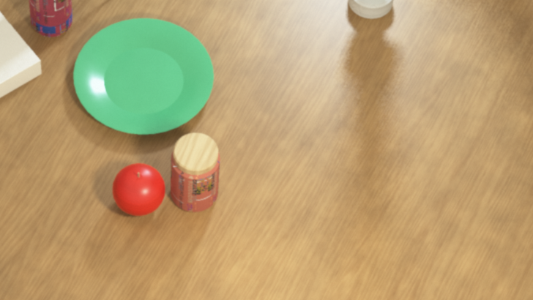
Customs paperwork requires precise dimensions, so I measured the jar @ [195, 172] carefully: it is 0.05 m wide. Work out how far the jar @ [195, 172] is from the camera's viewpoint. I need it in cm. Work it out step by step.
Actual size = 5.0 cm (from the question)
Edges: (170, 172), (219, 172)
Size in pixels = 219 - 170 = 49 px
Focal length ≈ 2120 px
Distance from the camera = focal length × actual size / size in pixels = 2120 × 5.0 / 49 = 216.3 cm
